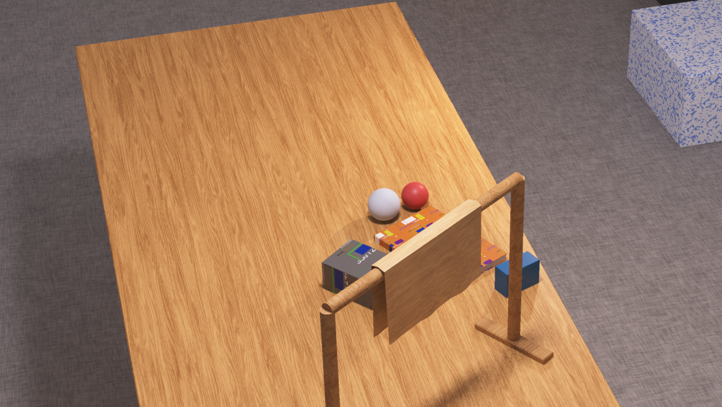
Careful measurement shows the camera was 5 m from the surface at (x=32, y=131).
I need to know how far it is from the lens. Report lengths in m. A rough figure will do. 5 m
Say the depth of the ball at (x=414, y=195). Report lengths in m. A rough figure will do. 3.3 m
